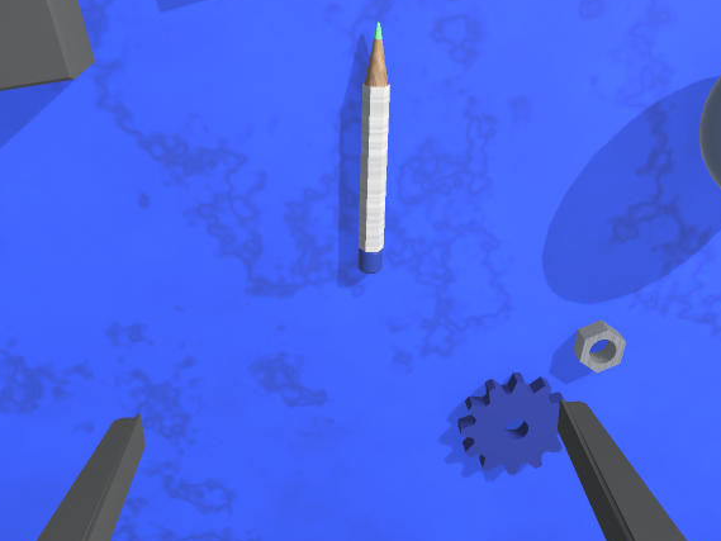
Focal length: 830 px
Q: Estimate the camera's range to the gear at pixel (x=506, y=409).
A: Approx. 38.1 cm
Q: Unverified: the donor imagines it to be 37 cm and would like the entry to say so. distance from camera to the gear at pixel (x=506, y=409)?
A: Approx. 38.1 cm
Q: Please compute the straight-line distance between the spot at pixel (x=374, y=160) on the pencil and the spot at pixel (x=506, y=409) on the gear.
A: Approx. 13.6 cm
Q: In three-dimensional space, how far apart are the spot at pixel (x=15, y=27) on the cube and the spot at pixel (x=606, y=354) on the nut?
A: Approx. 27.4 cm
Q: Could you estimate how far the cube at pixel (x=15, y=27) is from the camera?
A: Approx. 27.2 cm
